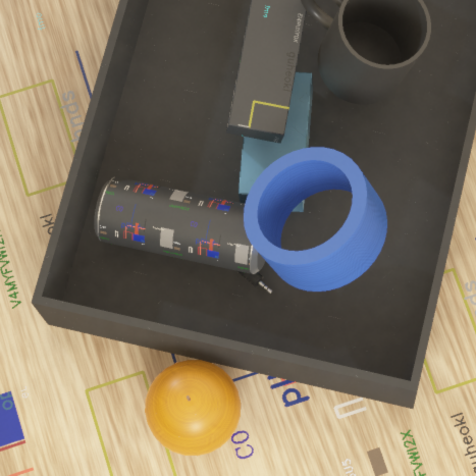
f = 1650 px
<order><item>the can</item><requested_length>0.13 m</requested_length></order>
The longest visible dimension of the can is 0.12 m.
